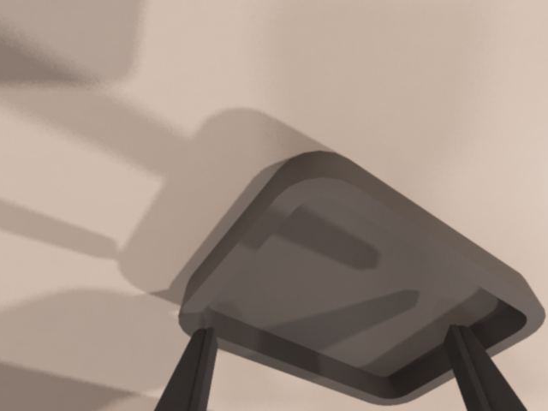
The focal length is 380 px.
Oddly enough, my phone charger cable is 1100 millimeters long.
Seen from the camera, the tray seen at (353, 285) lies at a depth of 117 millimeters.
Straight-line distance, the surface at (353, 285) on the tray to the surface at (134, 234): 66 millimeters.
